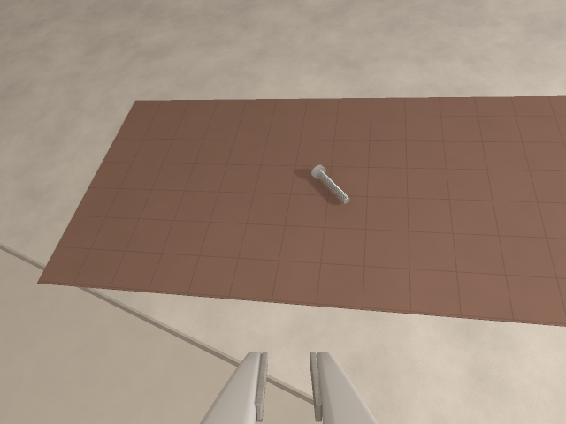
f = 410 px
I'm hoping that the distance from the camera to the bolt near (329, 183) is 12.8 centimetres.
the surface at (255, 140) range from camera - 49 centimetres.
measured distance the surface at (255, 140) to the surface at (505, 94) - 30.3 centimetres.
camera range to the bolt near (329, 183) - 42.1 centimetres.
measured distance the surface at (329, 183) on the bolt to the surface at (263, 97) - 18.2 centimetres.
